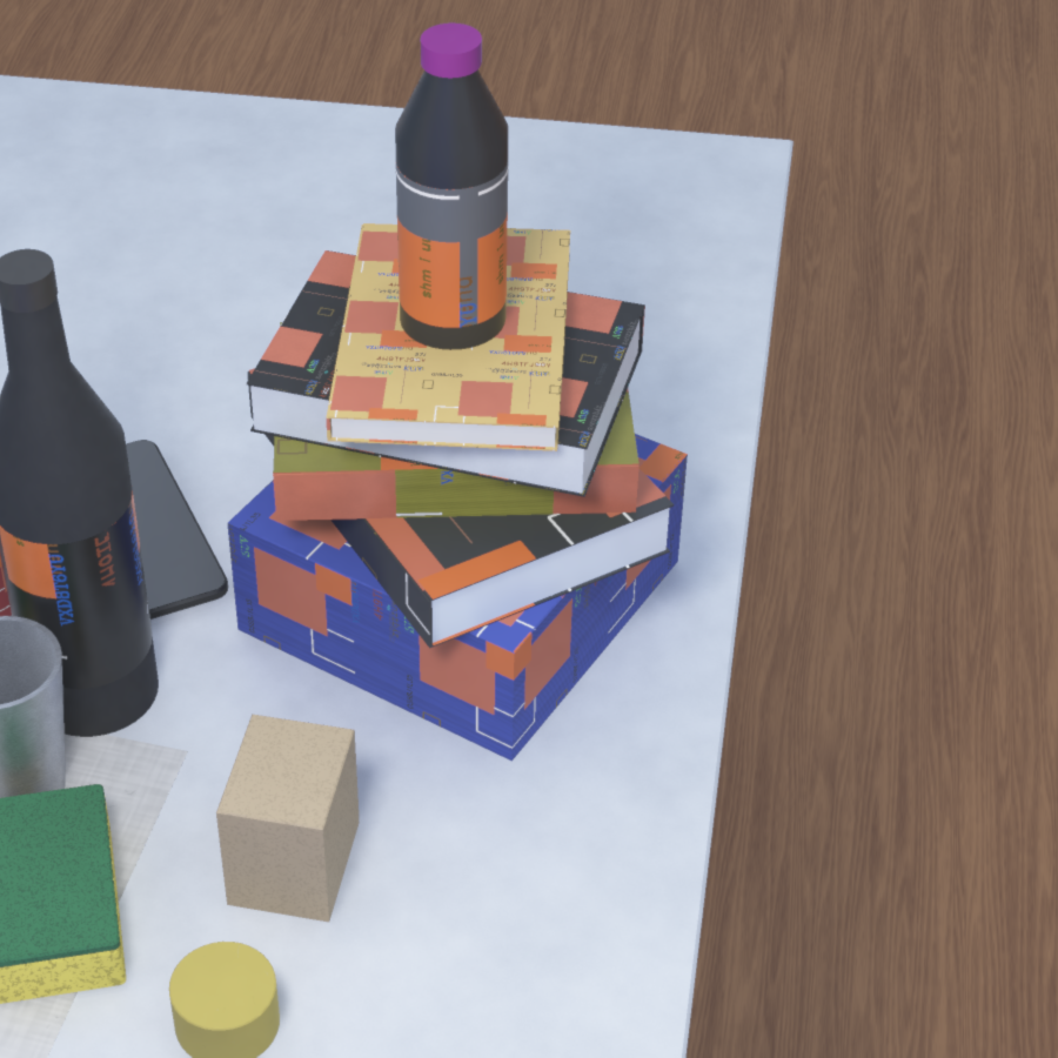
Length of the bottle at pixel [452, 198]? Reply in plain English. The span of the bottle at pixel [452, 198] along its longest direction is 17.5 cm.
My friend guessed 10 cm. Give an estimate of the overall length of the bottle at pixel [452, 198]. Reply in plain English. The span of the bottle at pixel [452, 198] along its longest direction is 17.5 cm.
